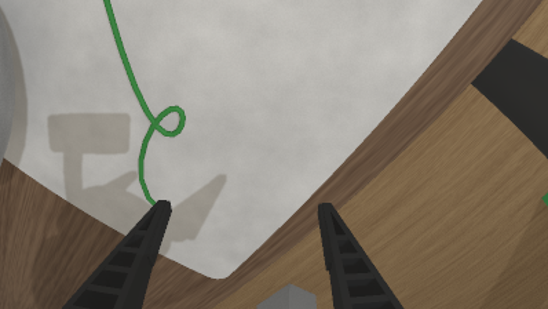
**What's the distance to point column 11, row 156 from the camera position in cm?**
around 24.3 cm

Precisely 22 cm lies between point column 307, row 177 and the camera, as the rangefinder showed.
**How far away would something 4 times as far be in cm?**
88 cm

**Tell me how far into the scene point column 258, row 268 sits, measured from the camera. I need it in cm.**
around 27.3 cm

